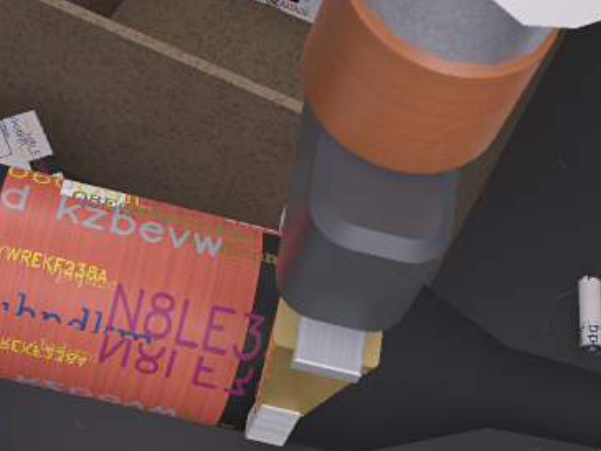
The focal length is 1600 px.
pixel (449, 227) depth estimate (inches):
18
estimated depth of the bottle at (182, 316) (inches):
22
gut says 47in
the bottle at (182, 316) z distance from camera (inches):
22
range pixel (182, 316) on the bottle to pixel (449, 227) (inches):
6
